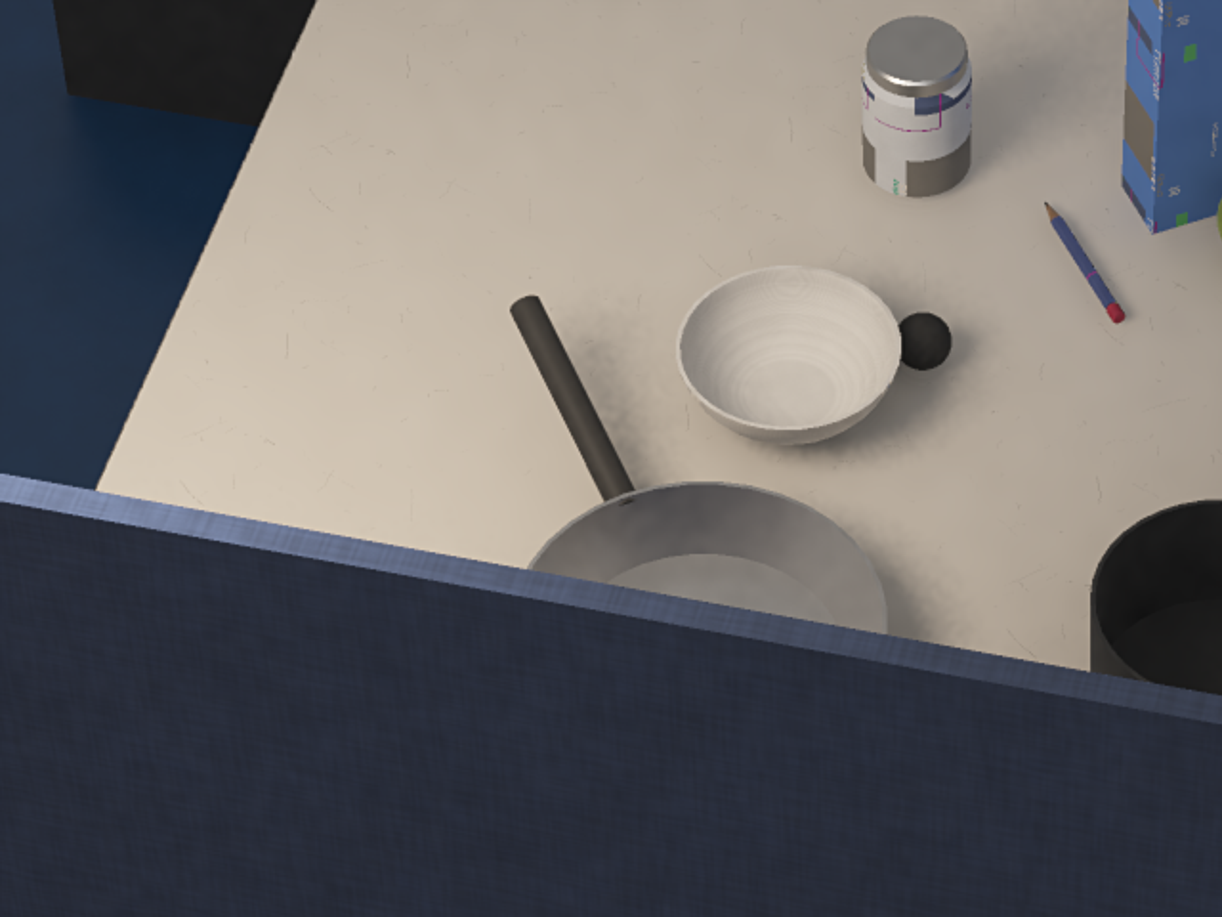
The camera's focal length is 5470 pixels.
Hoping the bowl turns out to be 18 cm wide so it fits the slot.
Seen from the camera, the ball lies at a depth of 364 cm.
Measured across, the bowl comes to 15 cm.
